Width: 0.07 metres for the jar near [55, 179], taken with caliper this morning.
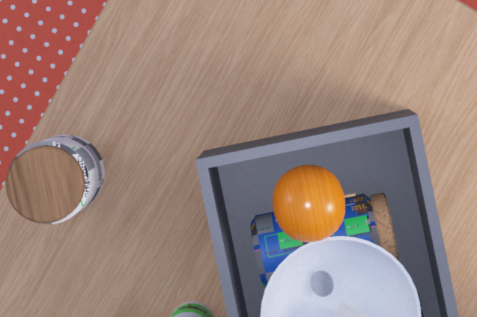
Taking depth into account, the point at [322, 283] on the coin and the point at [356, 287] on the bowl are 0.03 metres apart.
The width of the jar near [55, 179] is 0.07 metres.
